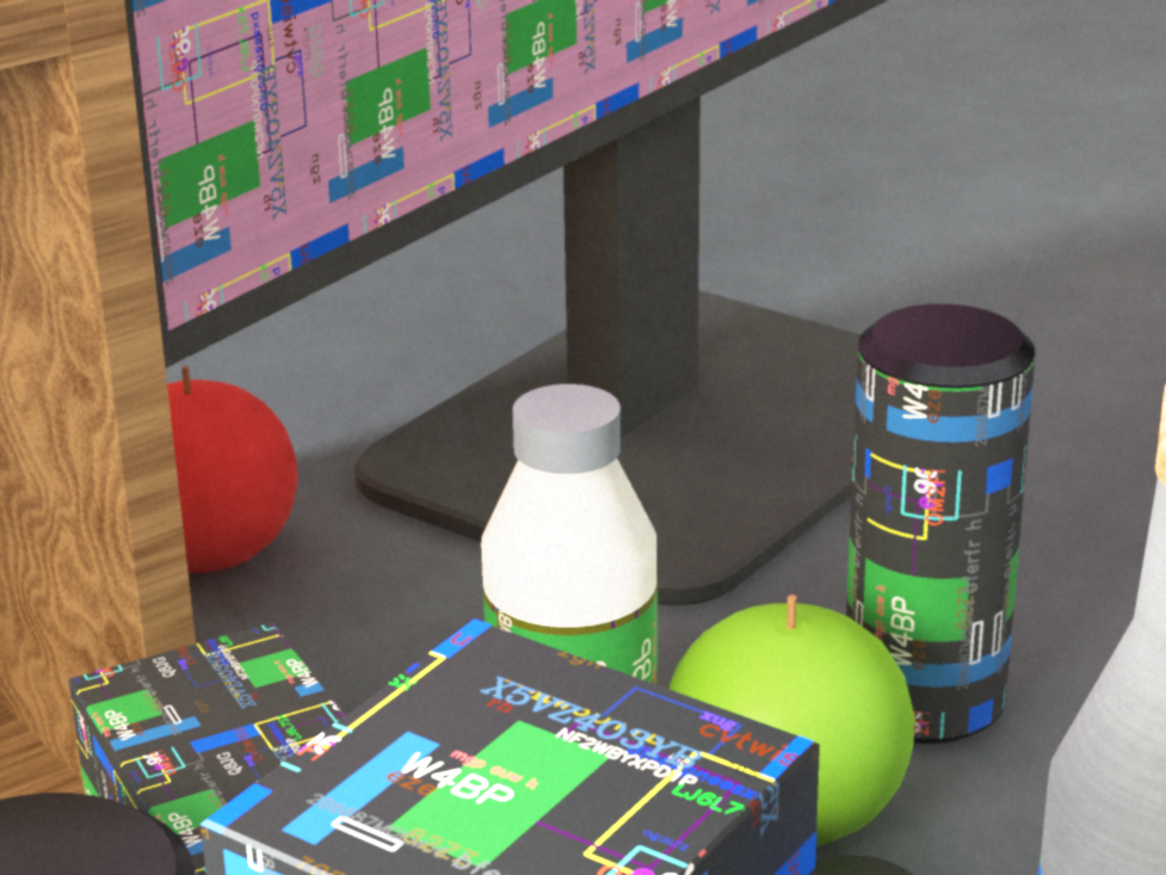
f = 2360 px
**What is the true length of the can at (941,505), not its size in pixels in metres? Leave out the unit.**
0.14

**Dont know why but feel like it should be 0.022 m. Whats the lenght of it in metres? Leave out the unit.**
0.14

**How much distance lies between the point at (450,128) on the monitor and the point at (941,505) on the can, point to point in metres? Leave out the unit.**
0.201

